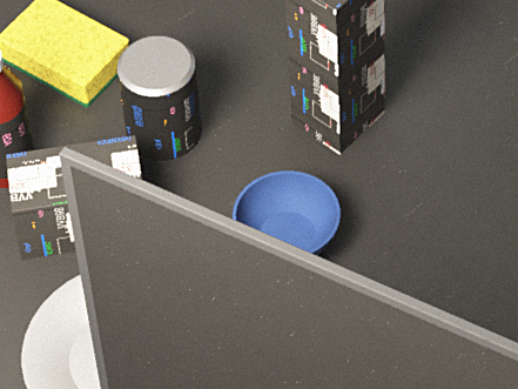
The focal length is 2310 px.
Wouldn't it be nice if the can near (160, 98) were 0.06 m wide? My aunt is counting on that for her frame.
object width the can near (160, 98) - 0.07 m
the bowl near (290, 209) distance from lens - 2.2 m
